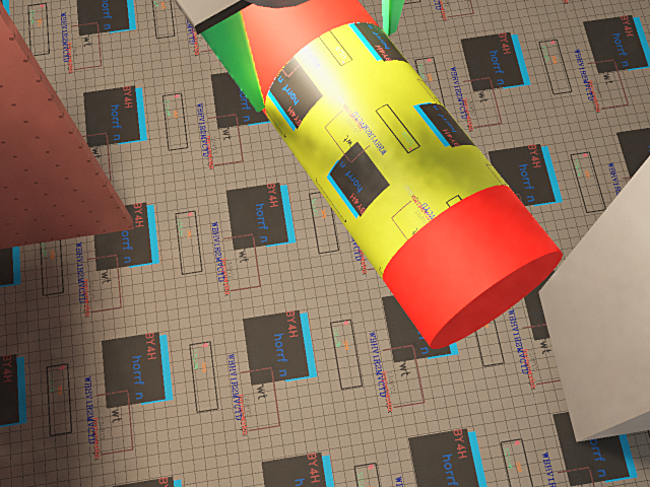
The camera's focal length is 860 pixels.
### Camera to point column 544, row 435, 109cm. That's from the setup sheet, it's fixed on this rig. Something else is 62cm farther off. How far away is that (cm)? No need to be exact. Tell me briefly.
It works out to 171cm.

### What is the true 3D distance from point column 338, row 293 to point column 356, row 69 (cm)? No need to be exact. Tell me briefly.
I get 85cm.

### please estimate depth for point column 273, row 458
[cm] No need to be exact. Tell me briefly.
108cm.

